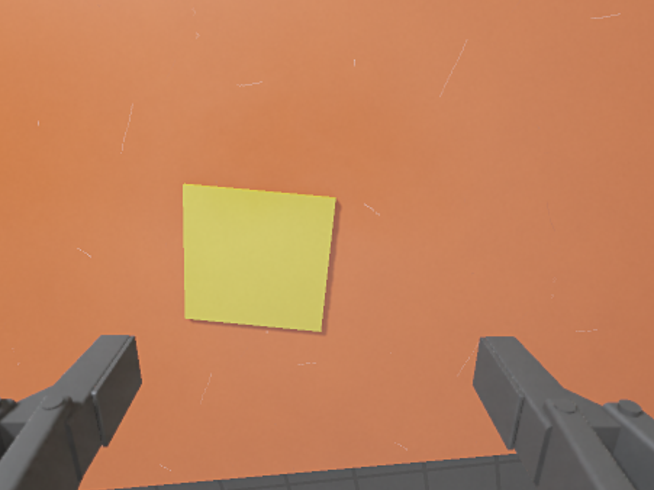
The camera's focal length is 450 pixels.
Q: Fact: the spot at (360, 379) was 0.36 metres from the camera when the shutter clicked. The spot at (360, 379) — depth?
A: 0.36 metres
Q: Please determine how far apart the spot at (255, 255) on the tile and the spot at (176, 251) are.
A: 0.06 metres
